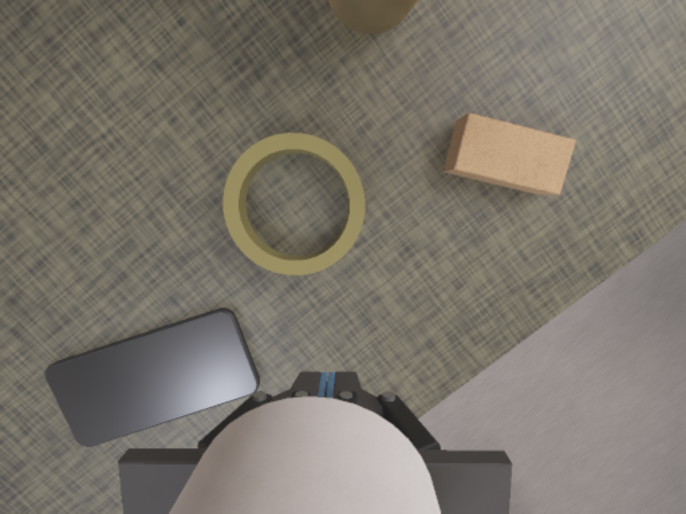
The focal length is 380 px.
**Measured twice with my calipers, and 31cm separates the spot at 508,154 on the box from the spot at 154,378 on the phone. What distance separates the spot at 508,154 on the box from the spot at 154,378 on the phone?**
31cm

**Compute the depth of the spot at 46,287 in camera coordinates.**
28.8cm

